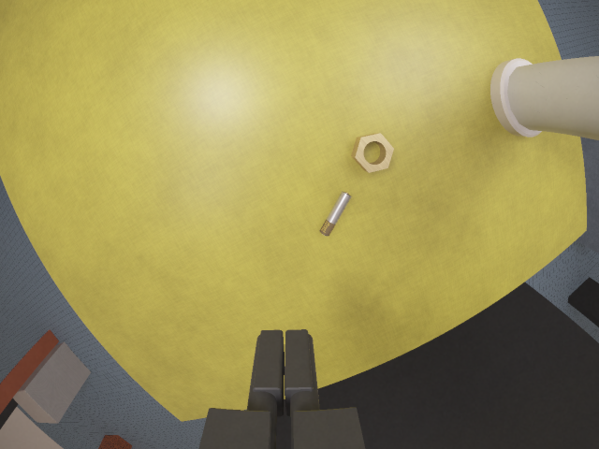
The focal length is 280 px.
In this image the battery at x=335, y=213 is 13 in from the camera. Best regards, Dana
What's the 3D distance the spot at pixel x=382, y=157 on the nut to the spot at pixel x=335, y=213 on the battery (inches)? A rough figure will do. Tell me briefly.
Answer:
3 in
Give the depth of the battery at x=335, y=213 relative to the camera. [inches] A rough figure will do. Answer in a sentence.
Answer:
That's 13 in.
